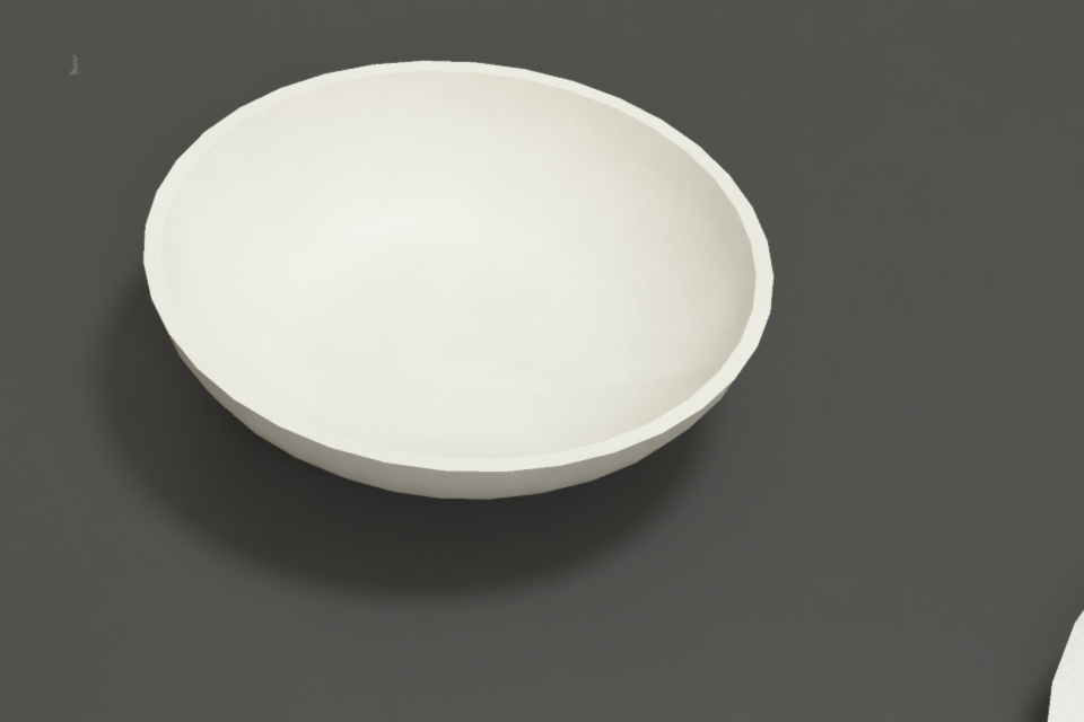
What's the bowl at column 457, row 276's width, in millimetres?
108 mm
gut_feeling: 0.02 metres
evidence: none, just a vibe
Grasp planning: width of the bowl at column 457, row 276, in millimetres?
108 mm
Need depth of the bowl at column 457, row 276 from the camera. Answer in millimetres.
574 mm
